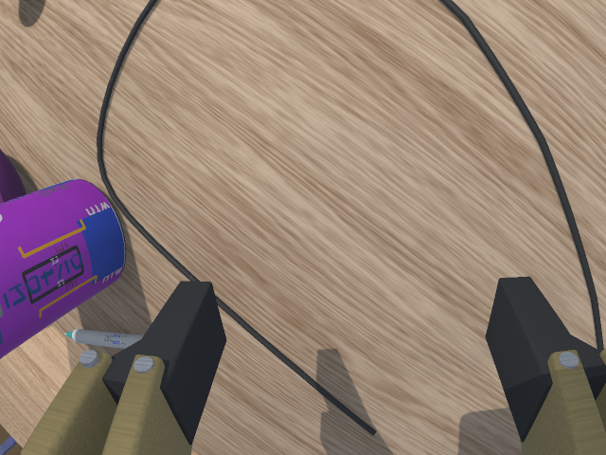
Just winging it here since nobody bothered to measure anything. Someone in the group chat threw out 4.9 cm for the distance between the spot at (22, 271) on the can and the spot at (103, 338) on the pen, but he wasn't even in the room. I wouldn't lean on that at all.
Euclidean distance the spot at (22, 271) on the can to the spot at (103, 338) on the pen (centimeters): 10.7
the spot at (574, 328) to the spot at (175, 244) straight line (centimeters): 19.6
